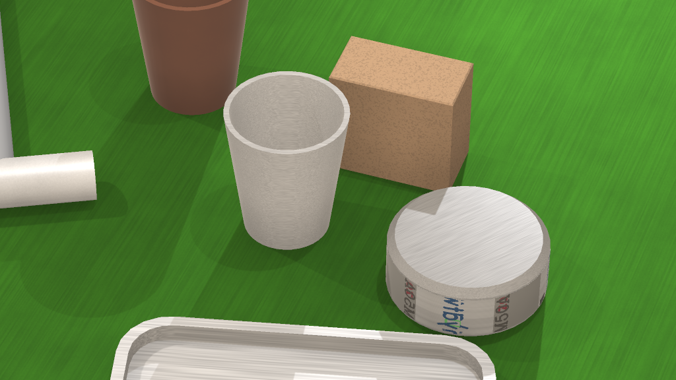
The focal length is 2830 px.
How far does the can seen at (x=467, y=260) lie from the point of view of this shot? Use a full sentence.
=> In camera coordinates, the can seen at (x=467, y=260) has a depth of 1.46 meters.
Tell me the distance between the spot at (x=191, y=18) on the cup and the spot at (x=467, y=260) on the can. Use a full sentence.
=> The spot at (x=191, y=18) on the cup and the spot at (x=467, y=260) on the can are 0.21 meters apart.
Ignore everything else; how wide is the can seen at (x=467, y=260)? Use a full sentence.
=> Width-wise, the can seen at (x=467, y=260) comes in at 0.08 meters.
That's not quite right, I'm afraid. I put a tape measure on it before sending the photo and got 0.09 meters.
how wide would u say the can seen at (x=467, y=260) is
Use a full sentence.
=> The can seen at (x=467, y=260) has a width of 0.09 meters.
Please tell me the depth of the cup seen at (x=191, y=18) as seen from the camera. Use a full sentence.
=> The depth of the cup seen at (x=191, y=18) is 1.65 meters.
